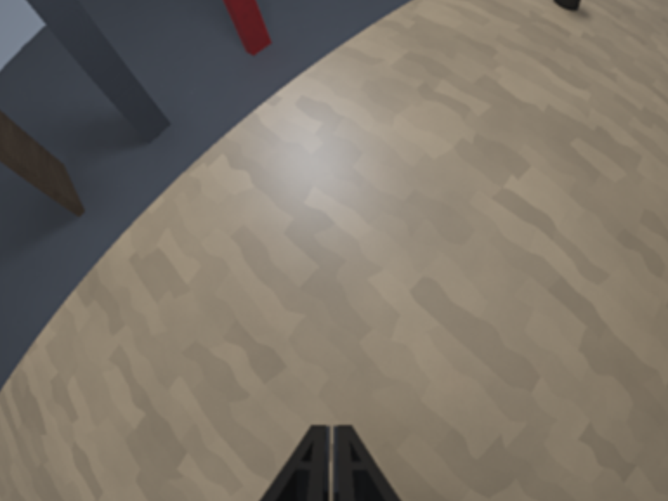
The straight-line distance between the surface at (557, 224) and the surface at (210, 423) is 18 cm.
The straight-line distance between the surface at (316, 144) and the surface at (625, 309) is 17 cm.
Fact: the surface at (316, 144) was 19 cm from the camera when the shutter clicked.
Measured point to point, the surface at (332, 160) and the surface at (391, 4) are 173 cm apart.
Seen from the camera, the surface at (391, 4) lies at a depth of 148 cm.
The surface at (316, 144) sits 19 cm from the camera.
